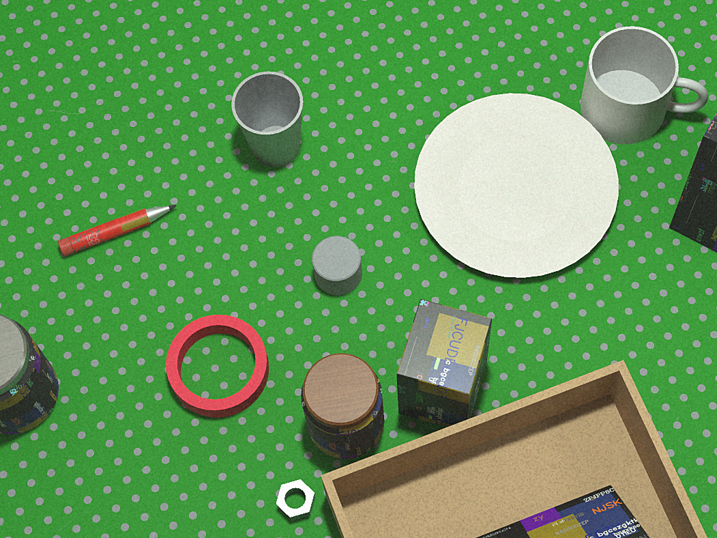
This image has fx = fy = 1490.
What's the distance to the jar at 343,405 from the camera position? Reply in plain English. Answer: 1.34 m from the camera.
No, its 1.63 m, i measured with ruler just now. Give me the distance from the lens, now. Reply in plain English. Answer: The camera is 1.63 m from the jar at 343,405.
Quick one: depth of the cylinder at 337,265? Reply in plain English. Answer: It's 1.78 m away.
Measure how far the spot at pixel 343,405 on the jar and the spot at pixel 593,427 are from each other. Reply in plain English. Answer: I get 0.32 m.
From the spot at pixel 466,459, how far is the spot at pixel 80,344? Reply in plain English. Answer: 0.49 m
